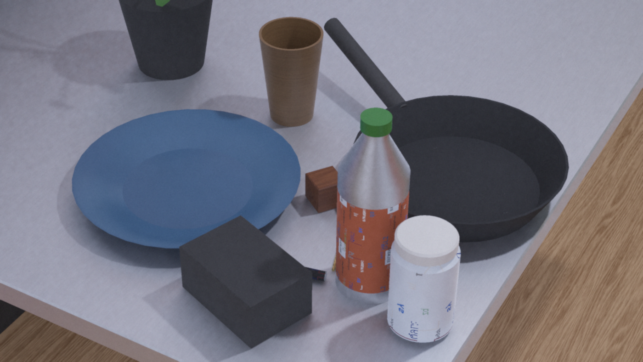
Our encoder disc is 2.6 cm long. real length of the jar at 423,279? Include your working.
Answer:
Depth ≈ 118.1 cm
Edge pixels: (416, 342), (429, 215)
Size in pixels = √((429 - 416)² + (342 - 215)²) = 128 px
Focal length ≈ 1230 px
True size = depth × size in pixels / focal length = 118.1 × 128 / 1230 = 12.3 cm
